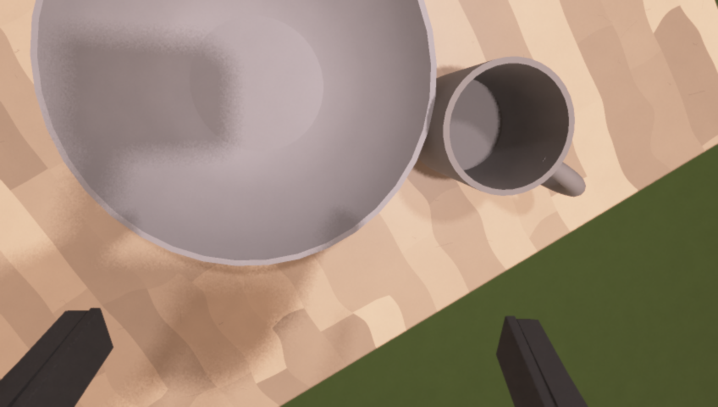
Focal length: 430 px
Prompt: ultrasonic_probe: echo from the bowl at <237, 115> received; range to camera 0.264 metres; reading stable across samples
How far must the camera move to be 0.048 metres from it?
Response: It works out to 0.216 metres.

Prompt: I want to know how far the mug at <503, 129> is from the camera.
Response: The camera is 0.281 metres from the mug at <503, 129>.

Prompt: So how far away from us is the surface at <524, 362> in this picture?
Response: The depth is 0.085 metres.

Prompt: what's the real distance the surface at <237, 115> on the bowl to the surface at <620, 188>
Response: It comes to 0.267 metres.

